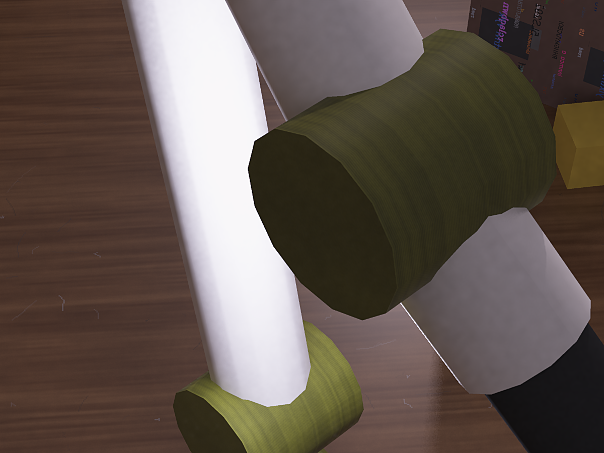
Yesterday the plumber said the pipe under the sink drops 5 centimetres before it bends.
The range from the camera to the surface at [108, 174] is 99.8 centimetres.
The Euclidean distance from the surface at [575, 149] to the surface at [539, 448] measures 52.9 centimetres.
